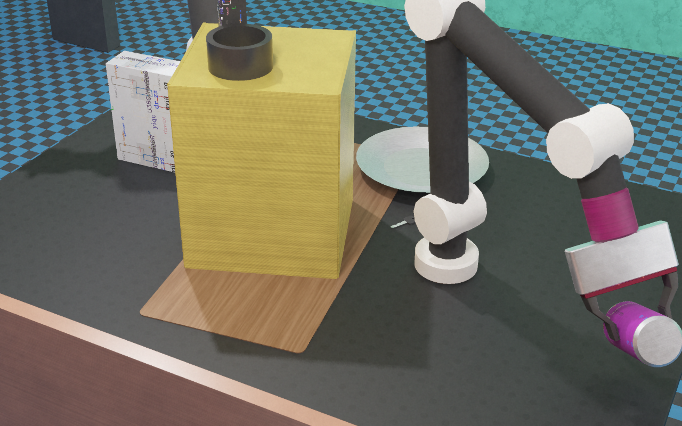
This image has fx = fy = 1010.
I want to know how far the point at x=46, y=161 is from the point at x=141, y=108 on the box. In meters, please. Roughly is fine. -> The point at x=141, y=108 on the box and the point at x=46, y=161 are 0.2m apart.
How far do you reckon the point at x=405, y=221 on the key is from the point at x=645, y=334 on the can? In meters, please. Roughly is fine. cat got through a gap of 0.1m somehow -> A straight line from the point at x=405, y=221 on the key to the point at x=645, y=334 on the can would be 0.5m long.
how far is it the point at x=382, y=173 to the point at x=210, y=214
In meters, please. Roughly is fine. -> The 3D distance between the point at x=382, y=173 and the point at x=210, y=214 comes to 0.4m.
